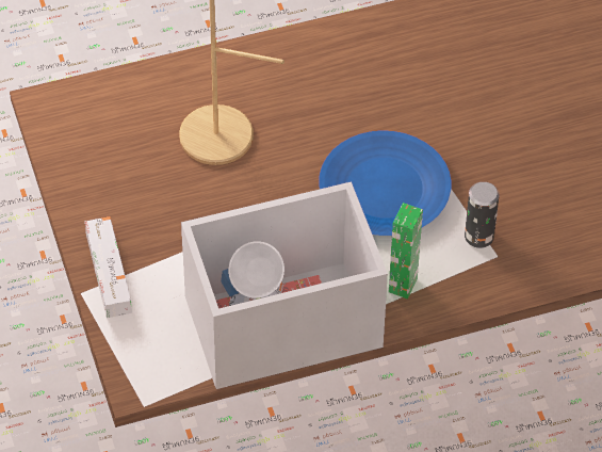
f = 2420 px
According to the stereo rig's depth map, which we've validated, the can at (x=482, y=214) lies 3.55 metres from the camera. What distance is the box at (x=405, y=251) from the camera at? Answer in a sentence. The depth is 3.47 metres.
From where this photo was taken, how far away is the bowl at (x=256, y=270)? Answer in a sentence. The camera is 3.44 metres from the bowl at (x=256, y=270).
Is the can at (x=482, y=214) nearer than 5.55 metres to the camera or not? Yes
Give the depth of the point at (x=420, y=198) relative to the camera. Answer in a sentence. The depth is 3.67 metres.
